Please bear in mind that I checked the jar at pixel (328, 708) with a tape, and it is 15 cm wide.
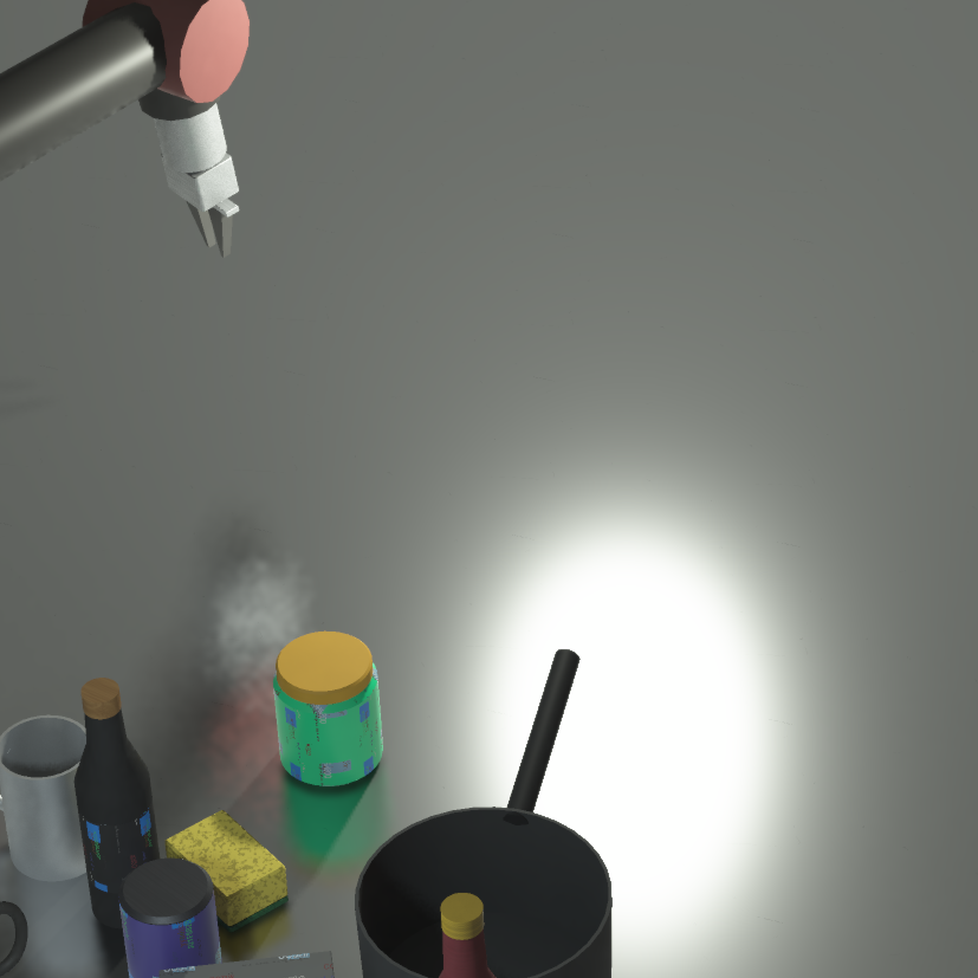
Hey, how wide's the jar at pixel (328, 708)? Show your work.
True span ~ 15.0 cm (given)
So the width is 15.0 cm.
